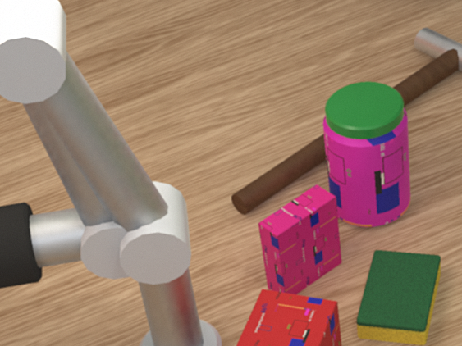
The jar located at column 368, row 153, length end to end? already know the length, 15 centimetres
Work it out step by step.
True span = 15.0 cm, as given
So the length is 15.0 cm.
